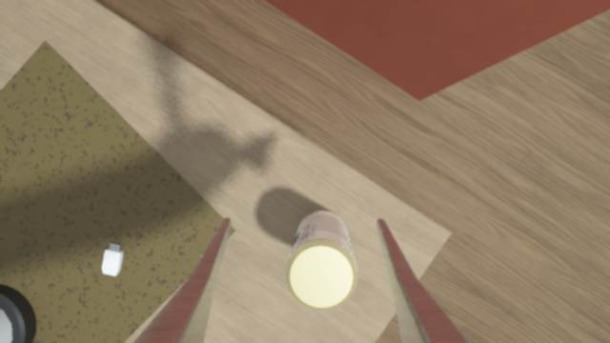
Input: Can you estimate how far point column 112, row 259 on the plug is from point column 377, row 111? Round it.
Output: 97 cm.
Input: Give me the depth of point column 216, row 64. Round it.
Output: 124 cm.
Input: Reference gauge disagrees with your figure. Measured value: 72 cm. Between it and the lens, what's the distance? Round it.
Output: 72 cm.
